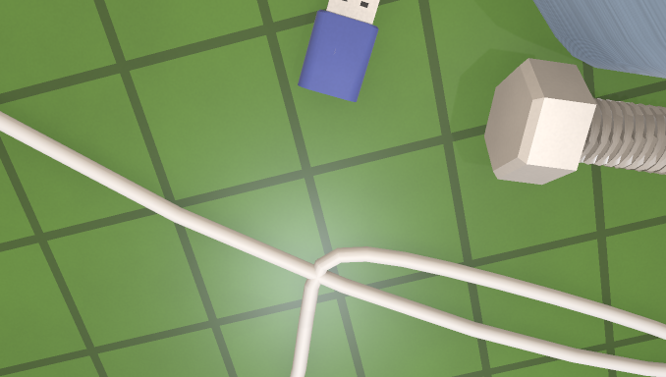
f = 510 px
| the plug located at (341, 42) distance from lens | 14.9 centimeters |
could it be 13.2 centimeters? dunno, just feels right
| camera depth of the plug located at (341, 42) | 14.9 centimeters |
